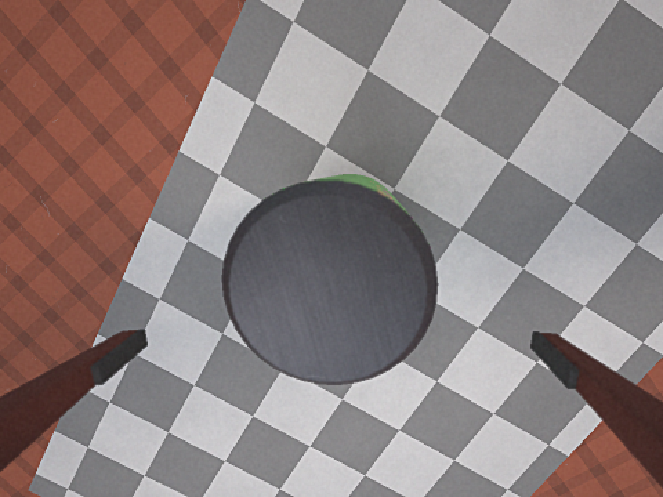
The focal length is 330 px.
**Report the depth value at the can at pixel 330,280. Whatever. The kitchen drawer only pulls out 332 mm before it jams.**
About 97 mm

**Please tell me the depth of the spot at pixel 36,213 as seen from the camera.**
About 239 mm

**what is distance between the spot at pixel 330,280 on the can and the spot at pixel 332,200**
About 23 mm

